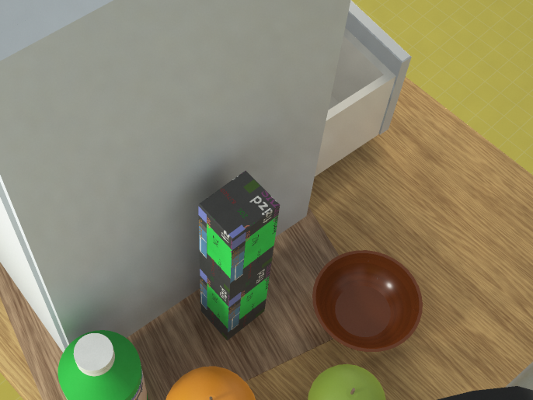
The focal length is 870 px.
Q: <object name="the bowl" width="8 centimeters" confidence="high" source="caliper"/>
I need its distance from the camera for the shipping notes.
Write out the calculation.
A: Actual span ≈ 8.0 cm, as given
Opposite edges: (312, 300), (422, 300)
Span in the image = 422 − 312 = 110 px
Distance = focal length × actual span ÷ span in the image = 870 × 8.0 ÷ 110 = 63.3 cm
